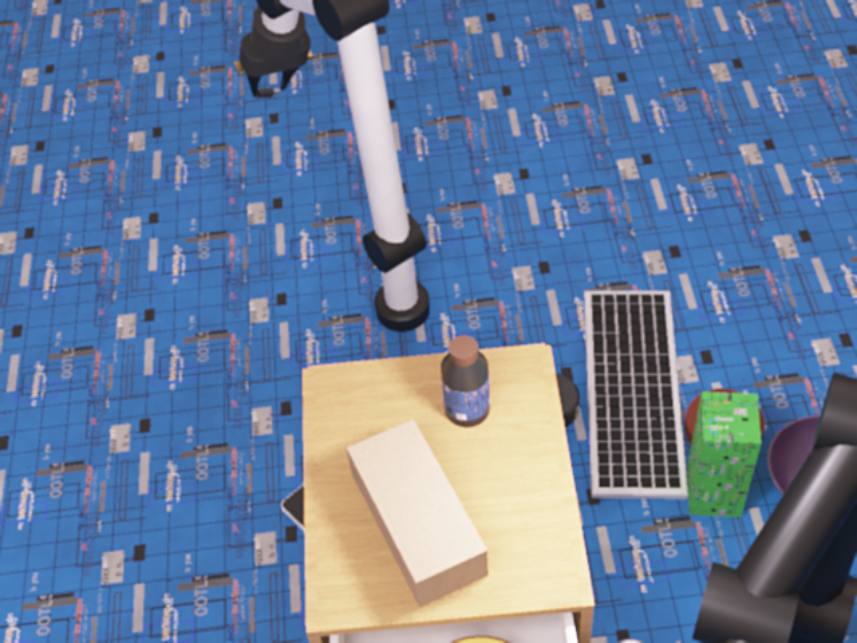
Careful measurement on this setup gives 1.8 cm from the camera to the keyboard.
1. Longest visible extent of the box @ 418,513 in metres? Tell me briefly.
I'd put the box @ 418,513 at 0.18 m.
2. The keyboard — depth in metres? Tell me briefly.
1.8 cm can't be right. It looks like about 1.8 m.
